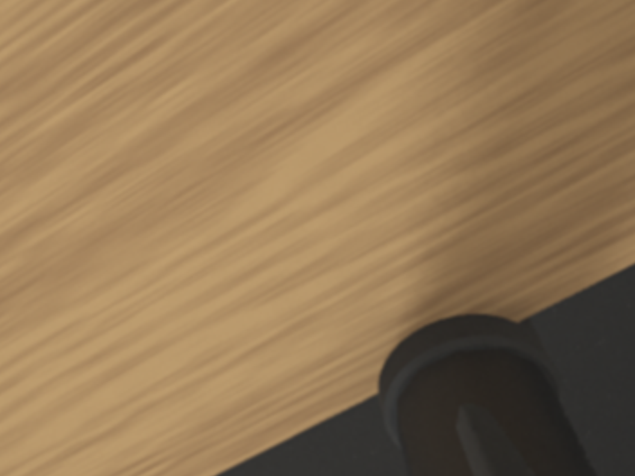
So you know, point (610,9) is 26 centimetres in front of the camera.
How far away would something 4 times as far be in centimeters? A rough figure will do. 104 centimetres.
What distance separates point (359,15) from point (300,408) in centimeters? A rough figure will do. Around 16 centimetres.
